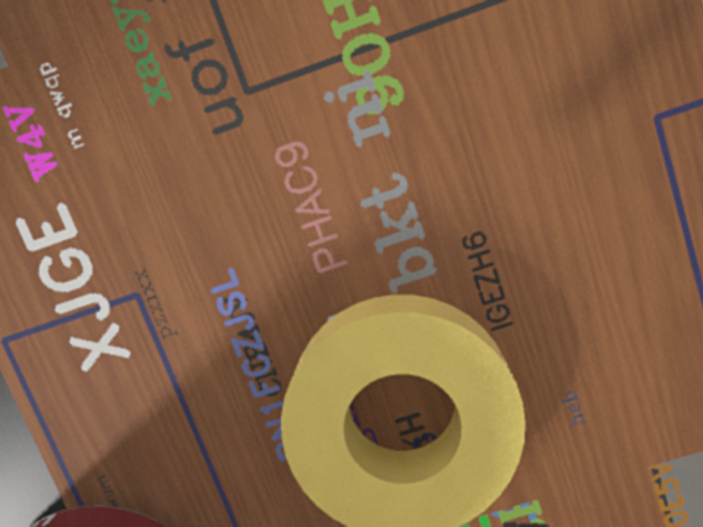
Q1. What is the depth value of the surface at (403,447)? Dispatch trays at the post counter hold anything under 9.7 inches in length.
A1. 7.7 inches.

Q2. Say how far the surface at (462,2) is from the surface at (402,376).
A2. 4.2 inches.

